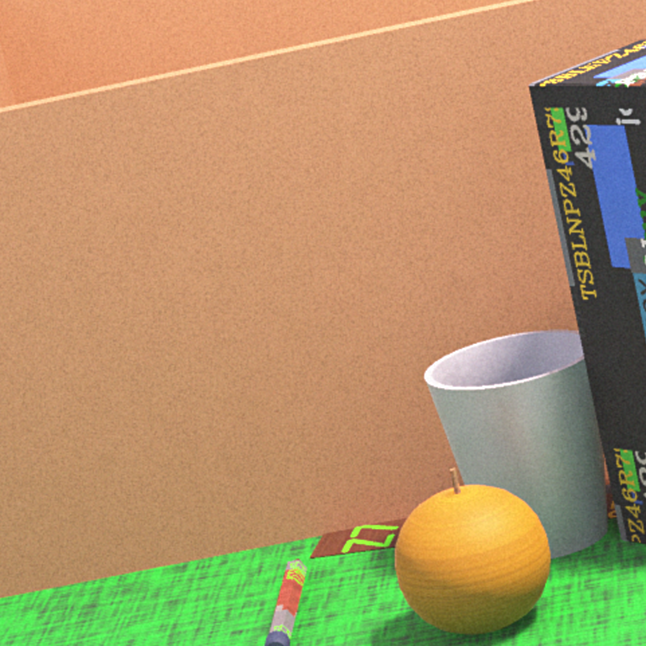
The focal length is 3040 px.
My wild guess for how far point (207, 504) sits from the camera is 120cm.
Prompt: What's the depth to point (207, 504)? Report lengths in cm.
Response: 138cm

